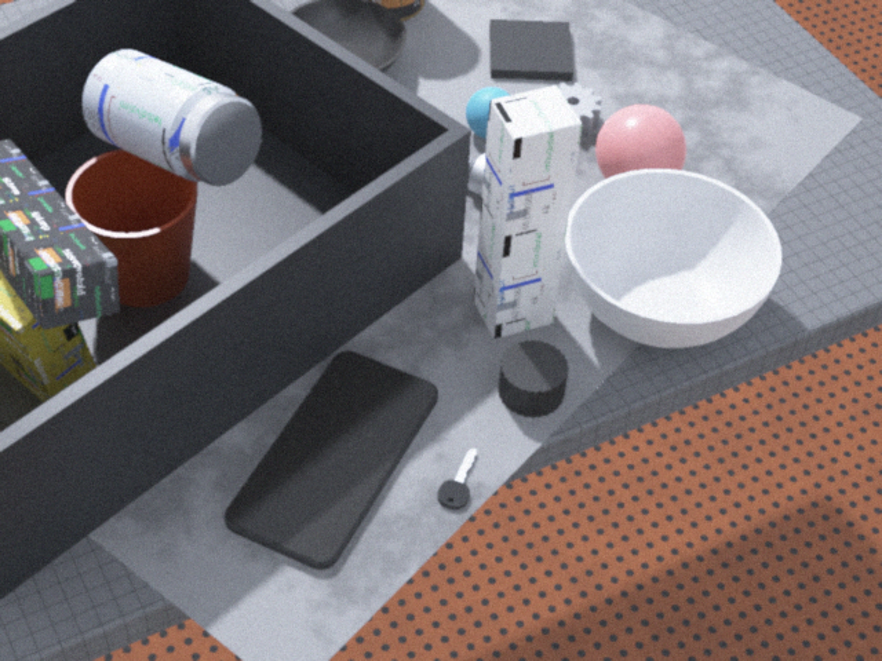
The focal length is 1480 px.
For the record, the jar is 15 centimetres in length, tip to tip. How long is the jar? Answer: 15 centimetres.
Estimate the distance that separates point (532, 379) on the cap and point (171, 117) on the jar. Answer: ~34.4 centimetres.
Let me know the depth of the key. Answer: ~112.9 centimetres.
